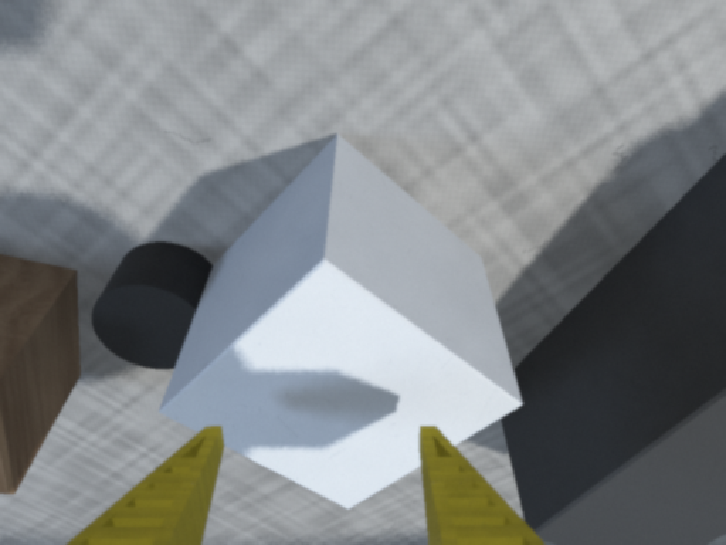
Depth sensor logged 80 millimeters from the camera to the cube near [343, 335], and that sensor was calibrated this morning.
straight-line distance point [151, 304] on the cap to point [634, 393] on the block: 95 millimeters
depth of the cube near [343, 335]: 80 millimeters
